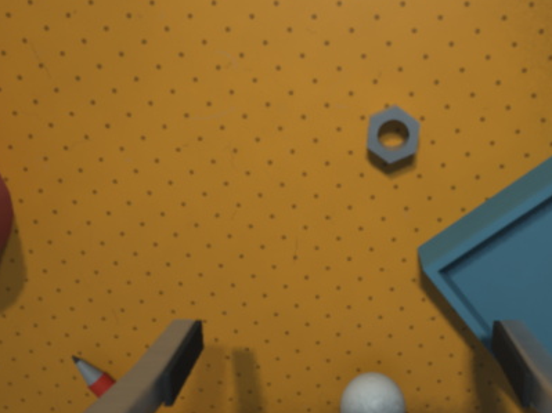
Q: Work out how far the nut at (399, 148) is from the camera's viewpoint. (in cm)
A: 16.9
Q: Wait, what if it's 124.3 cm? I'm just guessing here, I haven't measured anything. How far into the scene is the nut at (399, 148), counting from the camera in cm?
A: 16.9
